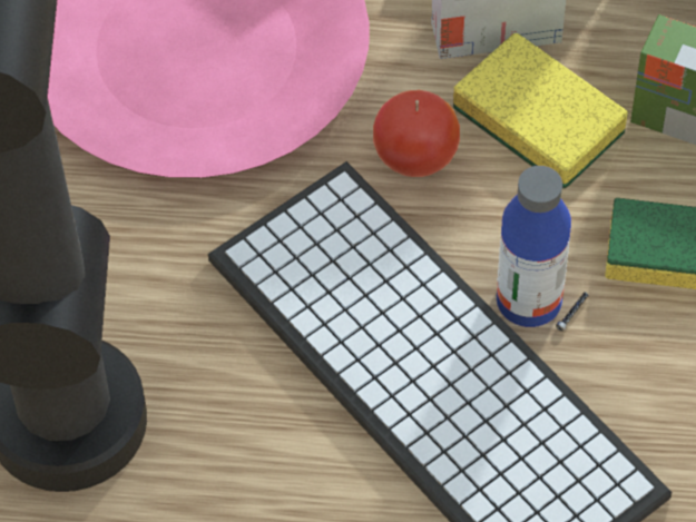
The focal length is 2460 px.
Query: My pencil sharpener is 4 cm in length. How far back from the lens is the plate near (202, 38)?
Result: 191 cm
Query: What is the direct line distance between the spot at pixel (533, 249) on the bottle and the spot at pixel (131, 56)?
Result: 40 cm
